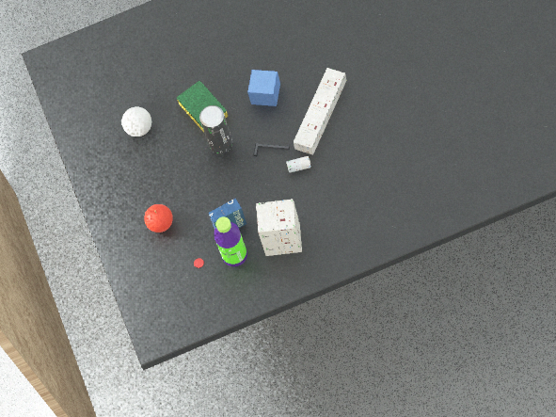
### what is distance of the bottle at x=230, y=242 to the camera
3.35 m.

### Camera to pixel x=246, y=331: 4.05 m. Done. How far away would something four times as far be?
16.2 m.

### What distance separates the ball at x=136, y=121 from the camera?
3.57 m.

